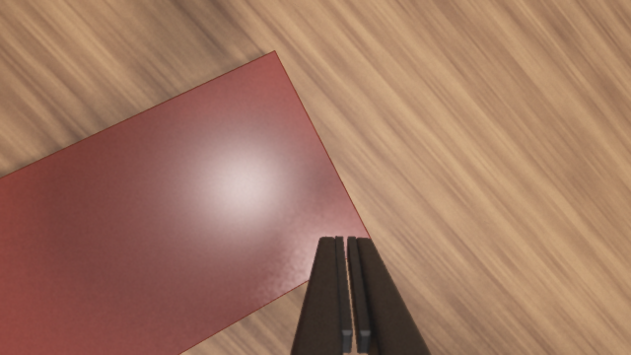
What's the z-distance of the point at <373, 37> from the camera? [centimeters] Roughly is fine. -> 20 cm.
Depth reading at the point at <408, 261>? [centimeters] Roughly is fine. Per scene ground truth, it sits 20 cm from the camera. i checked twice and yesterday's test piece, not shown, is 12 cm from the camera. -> 20 cm.
